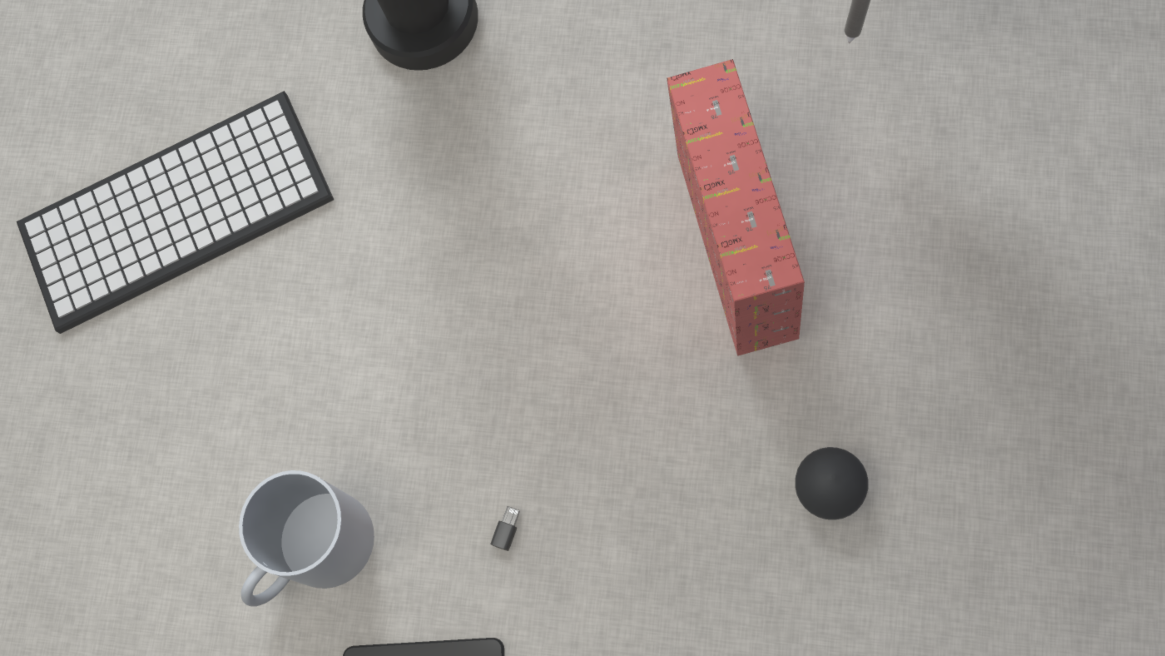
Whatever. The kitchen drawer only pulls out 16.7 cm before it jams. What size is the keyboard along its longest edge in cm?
30
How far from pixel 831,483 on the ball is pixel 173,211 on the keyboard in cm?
69.4
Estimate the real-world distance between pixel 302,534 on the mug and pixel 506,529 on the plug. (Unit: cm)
19.3
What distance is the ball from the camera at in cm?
115.3
